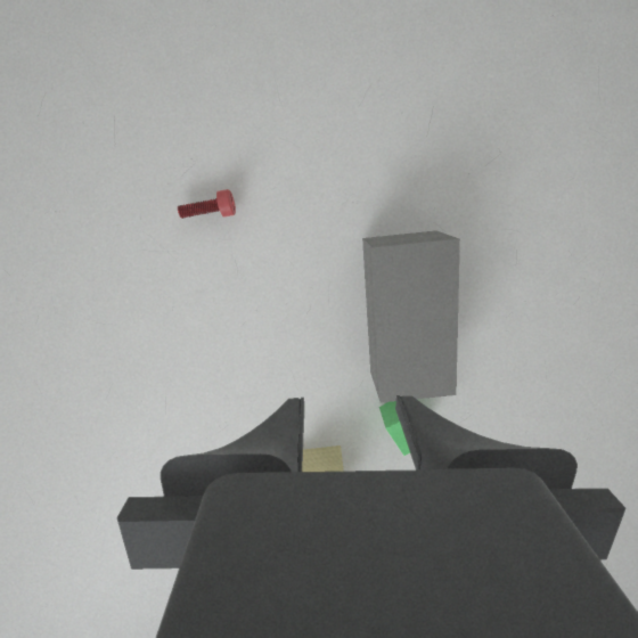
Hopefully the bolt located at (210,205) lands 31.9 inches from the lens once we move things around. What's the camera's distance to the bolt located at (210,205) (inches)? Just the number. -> 8.8
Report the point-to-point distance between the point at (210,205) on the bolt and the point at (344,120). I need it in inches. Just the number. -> 3.6
